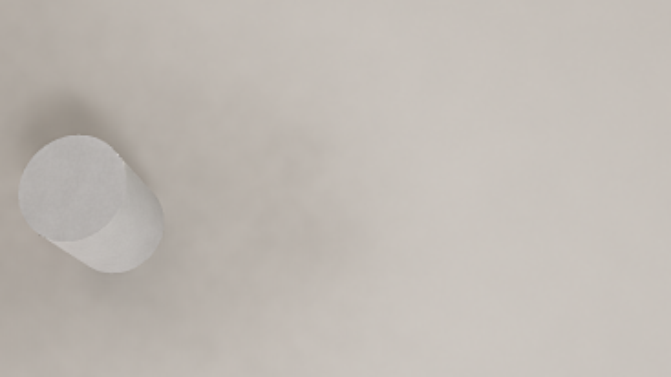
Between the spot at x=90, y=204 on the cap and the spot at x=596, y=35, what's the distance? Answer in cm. approximately 13.3 cm
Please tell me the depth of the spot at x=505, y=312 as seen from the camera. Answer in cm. approximately 20.2 cm
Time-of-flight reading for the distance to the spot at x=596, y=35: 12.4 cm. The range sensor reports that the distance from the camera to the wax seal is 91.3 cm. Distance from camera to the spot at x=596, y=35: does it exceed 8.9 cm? yes
